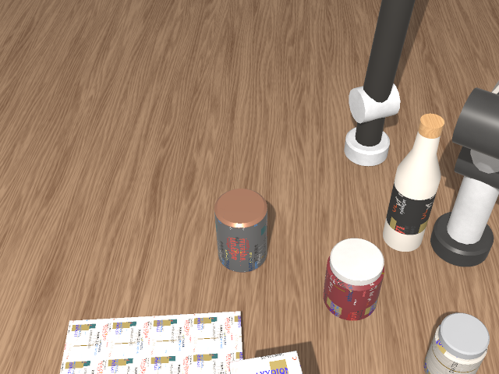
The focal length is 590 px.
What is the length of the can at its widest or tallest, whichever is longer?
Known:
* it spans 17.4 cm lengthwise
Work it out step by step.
Actual size ≈ 17.4 cm (your figure)
No estimate is needed, so the answer is 17.4 cm.
